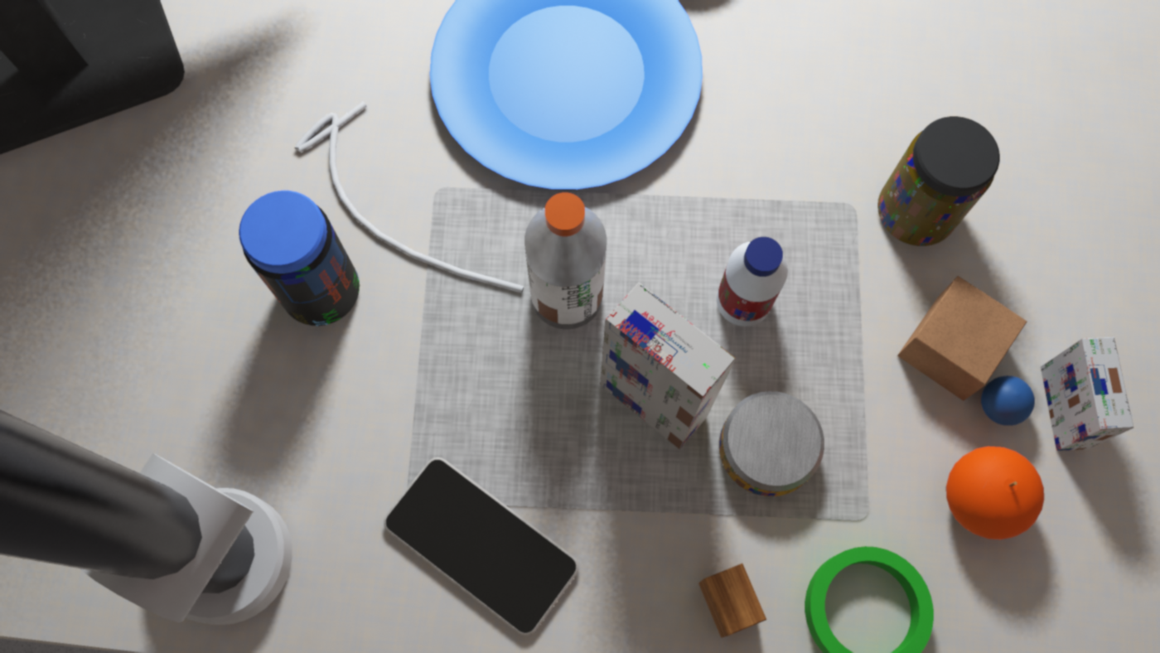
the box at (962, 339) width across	71 mm
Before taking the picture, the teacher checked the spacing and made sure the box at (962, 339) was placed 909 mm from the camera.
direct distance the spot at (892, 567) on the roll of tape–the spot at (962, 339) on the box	198 mm
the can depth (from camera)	899 mm
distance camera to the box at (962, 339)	909 mm
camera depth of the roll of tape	880 mm
